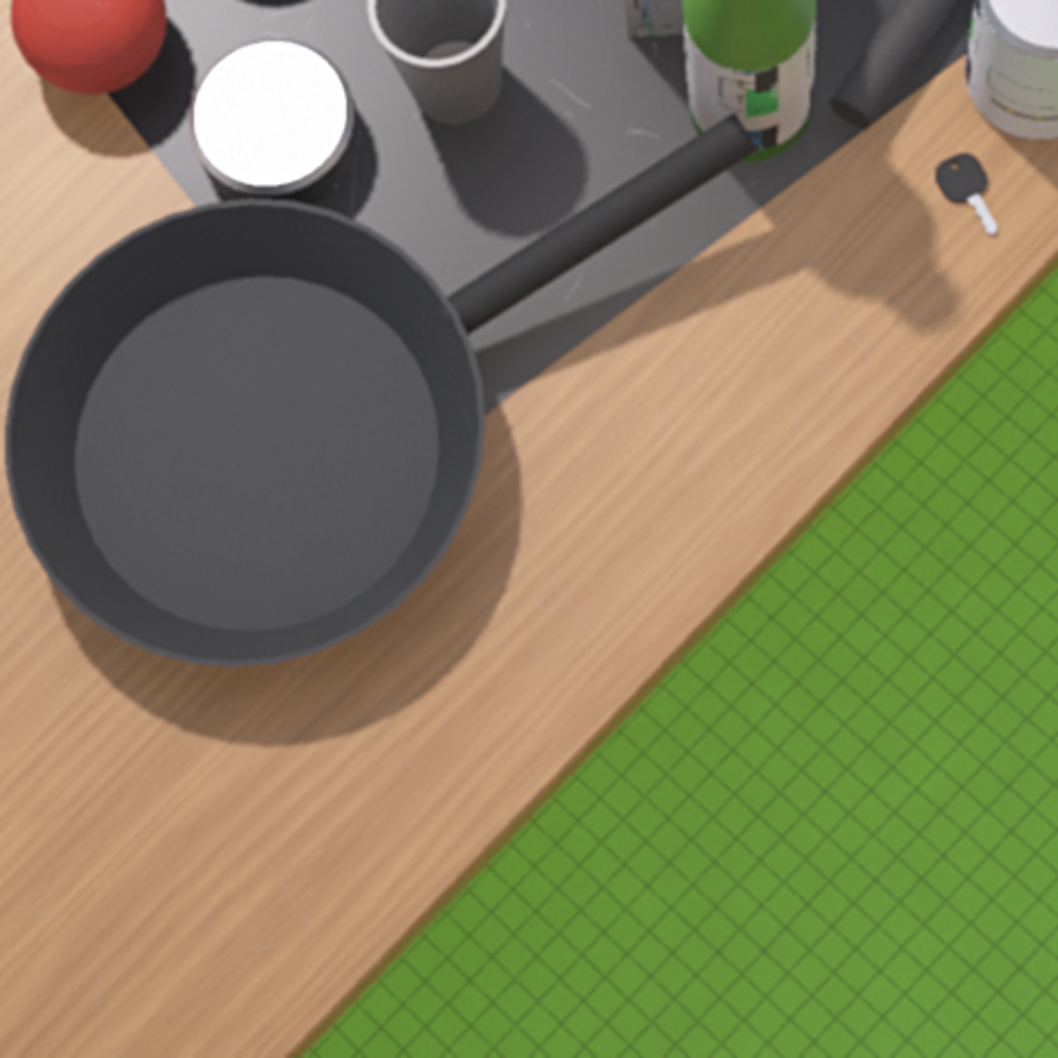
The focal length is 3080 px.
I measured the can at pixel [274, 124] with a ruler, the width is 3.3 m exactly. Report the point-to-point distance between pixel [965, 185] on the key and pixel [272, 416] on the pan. 0.37 m.
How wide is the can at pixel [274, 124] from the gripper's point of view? 3.3 m can't be right. It looks like about 0.09 m.
